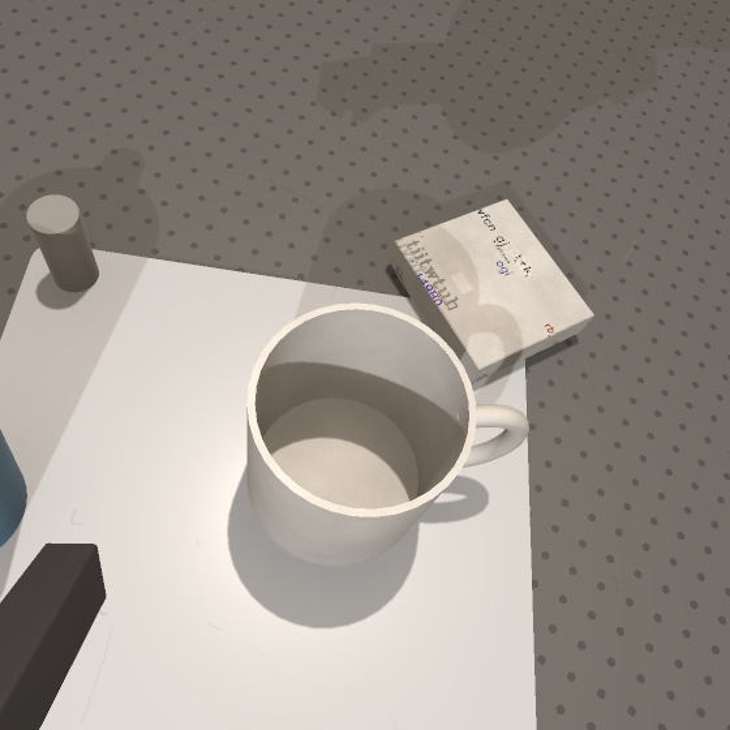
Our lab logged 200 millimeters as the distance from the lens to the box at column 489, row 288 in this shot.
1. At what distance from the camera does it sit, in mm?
200 millimeters
